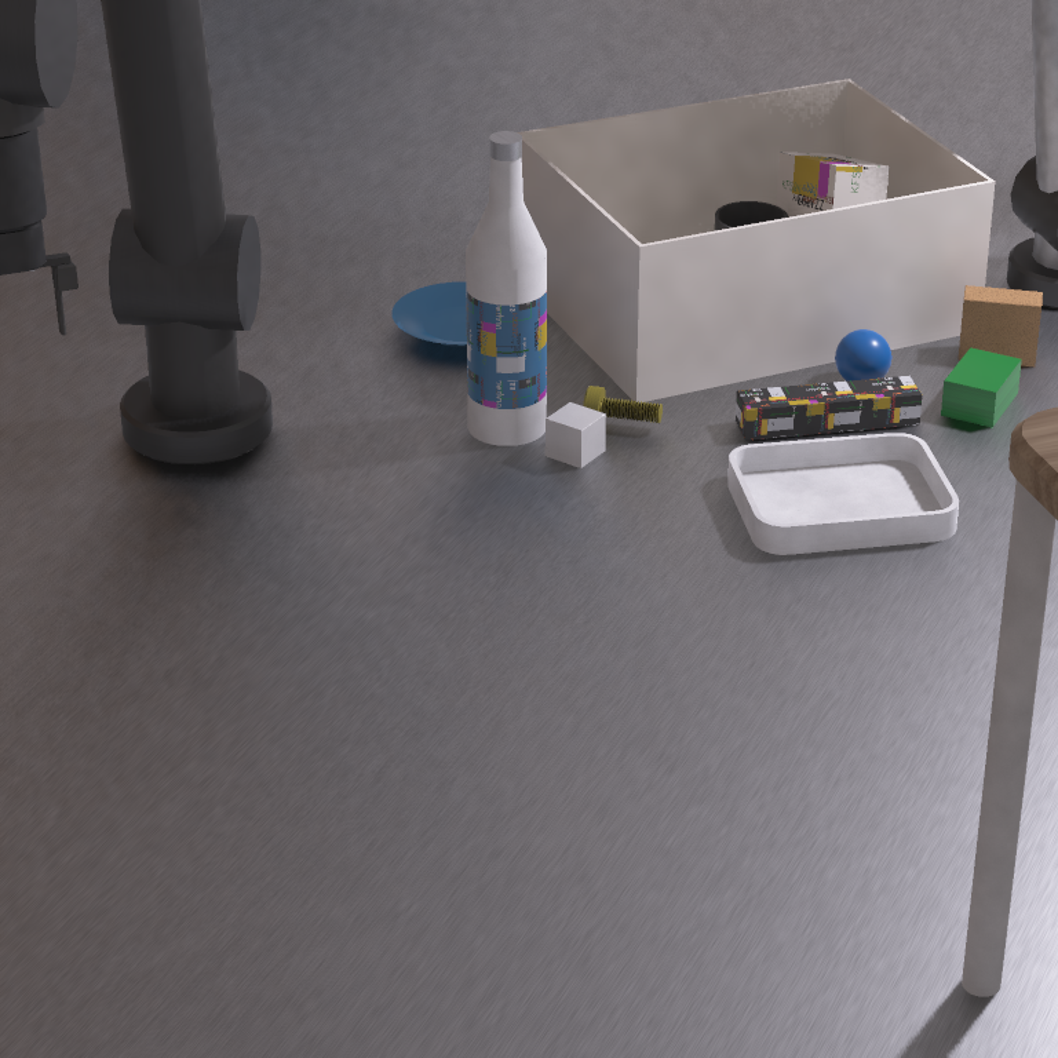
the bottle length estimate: 0.31 m
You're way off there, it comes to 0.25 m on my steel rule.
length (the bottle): 0.25 m
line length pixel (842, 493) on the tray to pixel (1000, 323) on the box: 0.27 m
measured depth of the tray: 2.04 m
